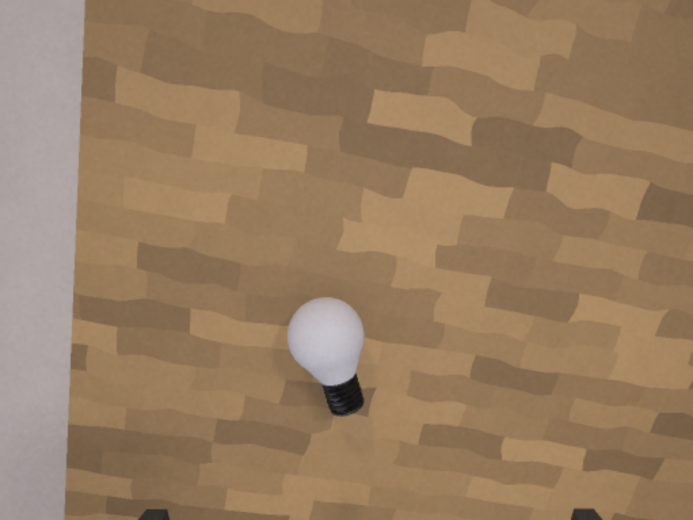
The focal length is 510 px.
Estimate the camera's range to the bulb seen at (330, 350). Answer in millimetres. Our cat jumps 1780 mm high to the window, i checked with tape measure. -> 147
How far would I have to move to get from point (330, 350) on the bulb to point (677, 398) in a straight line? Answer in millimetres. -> 135
